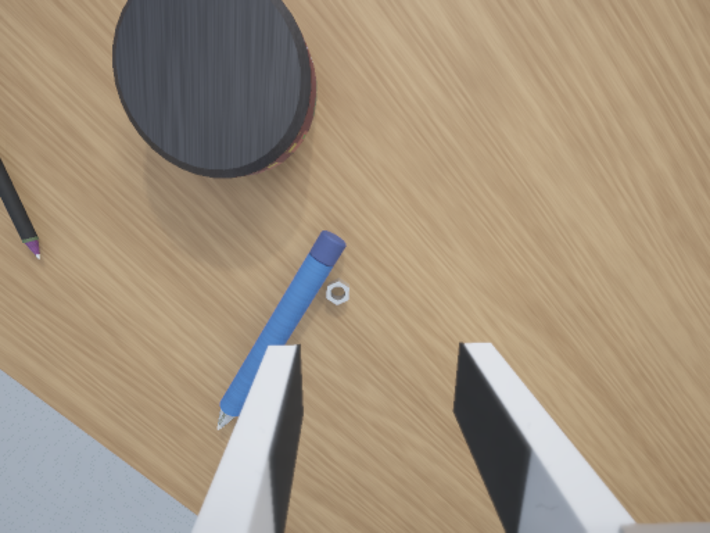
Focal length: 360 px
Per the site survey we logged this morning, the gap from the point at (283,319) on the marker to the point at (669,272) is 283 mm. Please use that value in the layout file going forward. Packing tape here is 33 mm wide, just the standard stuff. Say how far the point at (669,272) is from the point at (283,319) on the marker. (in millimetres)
283 mm
